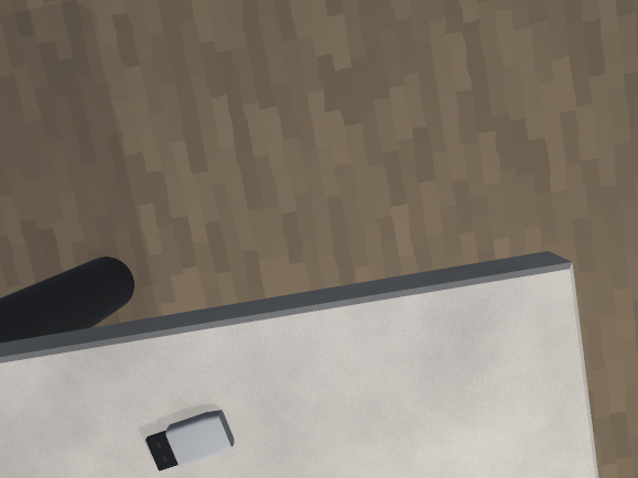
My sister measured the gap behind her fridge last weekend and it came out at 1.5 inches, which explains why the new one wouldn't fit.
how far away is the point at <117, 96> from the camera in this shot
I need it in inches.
36.3 inches
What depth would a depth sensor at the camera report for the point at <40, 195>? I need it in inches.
37.3 inches
